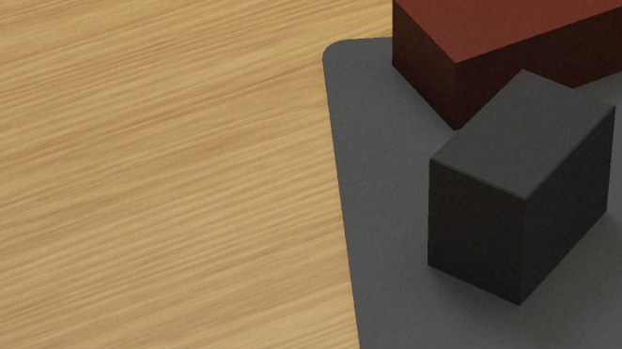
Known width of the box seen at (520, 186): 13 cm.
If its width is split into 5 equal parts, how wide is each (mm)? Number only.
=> 26
